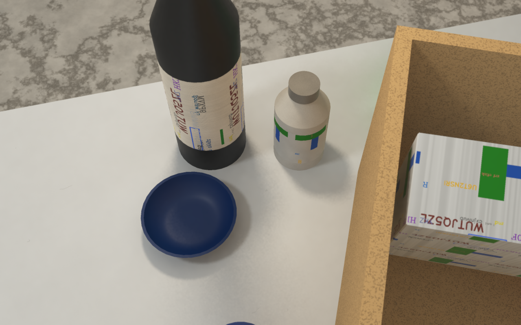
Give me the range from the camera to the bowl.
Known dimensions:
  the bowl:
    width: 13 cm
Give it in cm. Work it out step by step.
Actual size = 13.0 cm (as stated)
Edge pixels: (141, 214), (236, 214)
Size in pixels = 236 - 141 = 95 px
Focal length ~ 580 px
Distance from the camera = focal length * actual size / size in pixels = 580 * 13.0 / 95 = 79.4 cm
